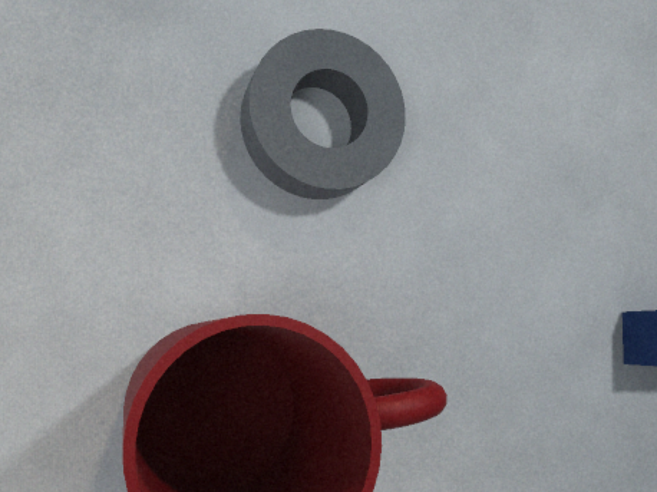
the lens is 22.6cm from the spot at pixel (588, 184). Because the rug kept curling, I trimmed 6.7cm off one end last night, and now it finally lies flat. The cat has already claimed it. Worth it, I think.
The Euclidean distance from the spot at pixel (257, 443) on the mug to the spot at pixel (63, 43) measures 12.7cm.
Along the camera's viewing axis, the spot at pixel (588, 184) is 22.6cm out.
